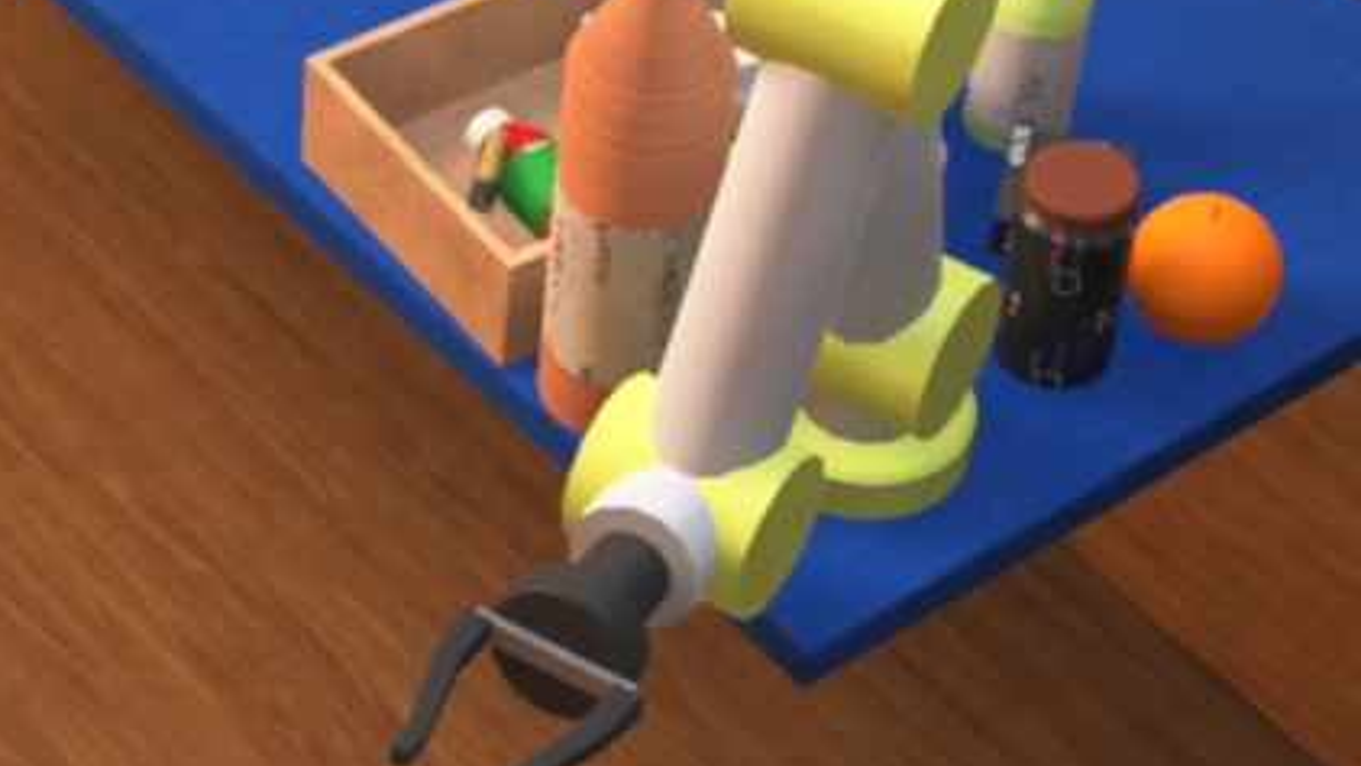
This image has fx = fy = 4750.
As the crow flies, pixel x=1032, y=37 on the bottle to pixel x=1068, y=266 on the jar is 0.2 m.
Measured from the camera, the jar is 2.52 m away.
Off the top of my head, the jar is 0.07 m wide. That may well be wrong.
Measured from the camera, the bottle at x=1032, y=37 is 2.67 m away.
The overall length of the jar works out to 0.14 m.
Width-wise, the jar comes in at 0.06 m.
